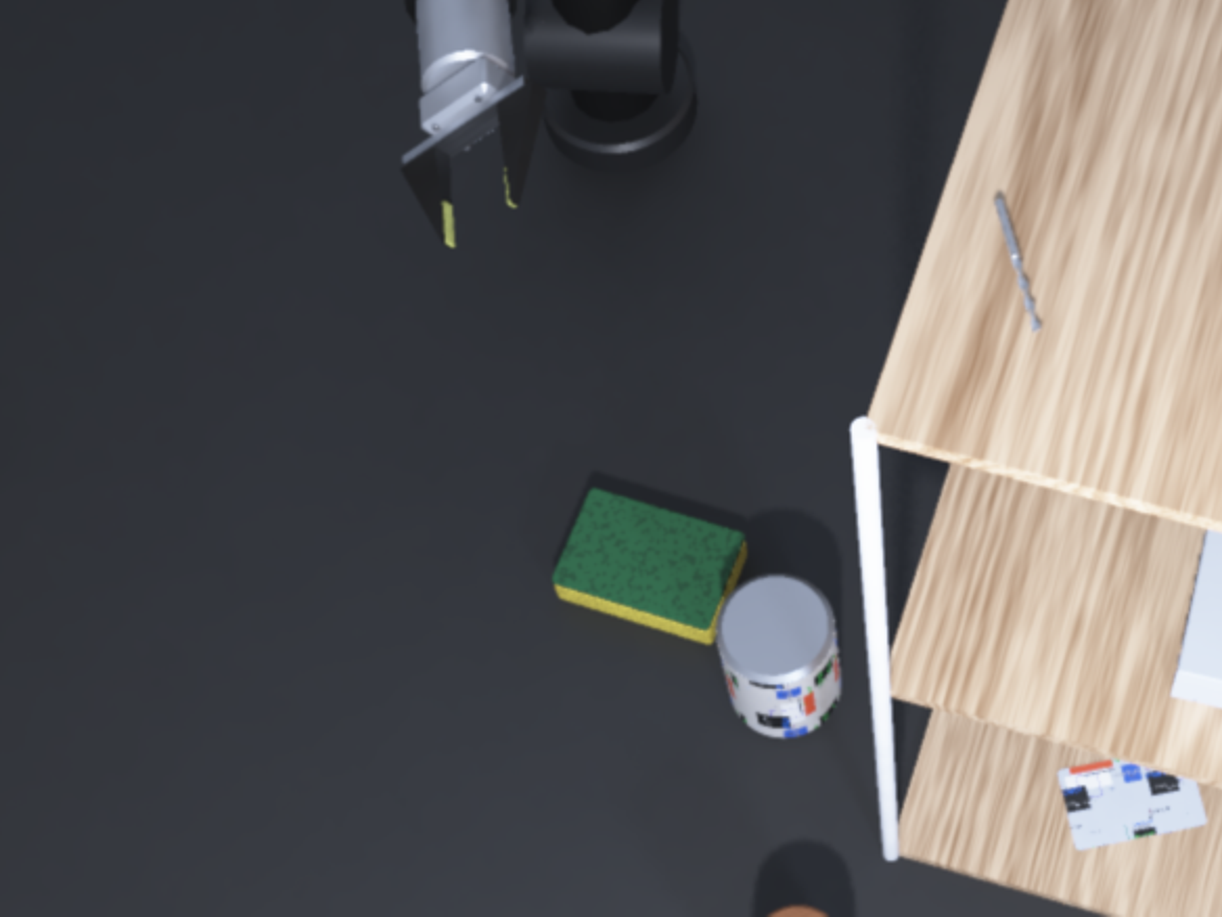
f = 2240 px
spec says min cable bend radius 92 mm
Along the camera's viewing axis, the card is 1441 mm out.
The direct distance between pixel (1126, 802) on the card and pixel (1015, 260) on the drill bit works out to 613 mm.
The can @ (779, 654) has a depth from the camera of 1384 mm.
